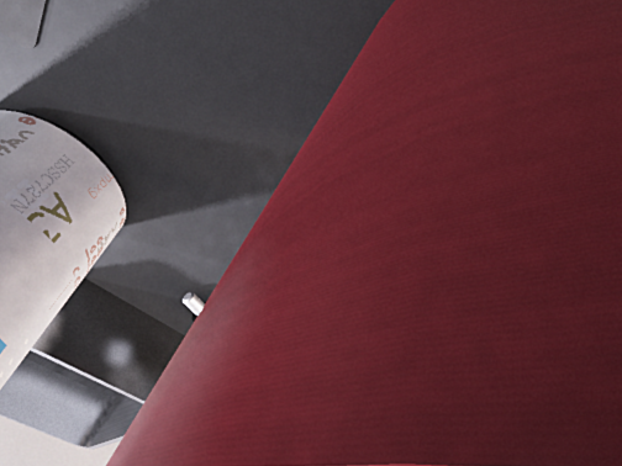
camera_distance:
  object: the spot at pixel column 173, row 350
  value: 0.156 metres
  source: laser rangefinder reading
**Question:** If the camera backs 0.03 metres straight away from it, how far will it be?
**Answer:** 0.186 metres

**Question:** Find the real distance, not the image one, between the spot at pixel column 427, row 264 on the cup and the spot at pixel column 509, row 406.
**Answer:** approximately 0.004 metres

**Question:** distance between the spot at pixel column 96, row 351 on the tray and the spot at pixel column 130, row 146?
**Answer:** approximately 0.078 metres

